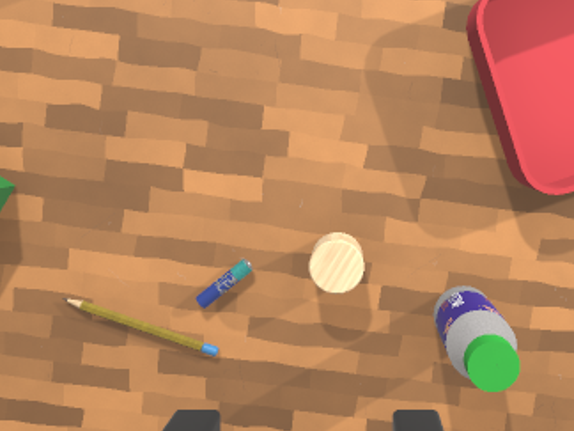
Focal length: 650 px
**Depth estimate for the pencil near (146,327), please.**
472 millimetres.

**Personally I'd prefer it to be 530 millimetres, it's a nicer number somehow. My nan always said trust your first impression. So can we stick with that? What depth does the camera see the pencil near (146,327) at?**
472 millimetres.

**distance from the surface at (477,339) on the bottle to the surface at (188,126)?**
239 millimetres.

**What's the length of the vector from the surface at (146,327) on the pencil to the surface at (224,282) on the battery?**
66 millimetres.

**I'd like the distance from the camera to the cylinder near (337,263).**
426 millimetres.

